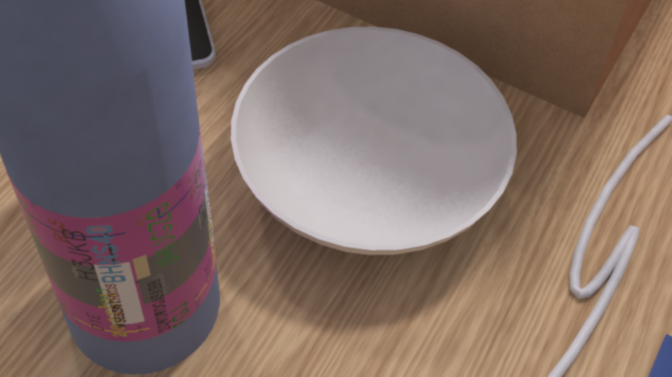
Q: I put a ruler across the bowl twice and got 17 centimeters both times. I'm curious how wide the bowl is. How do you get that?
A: Physical size ~ 17.0 cm (your figure)
Answer: 17.0 cm
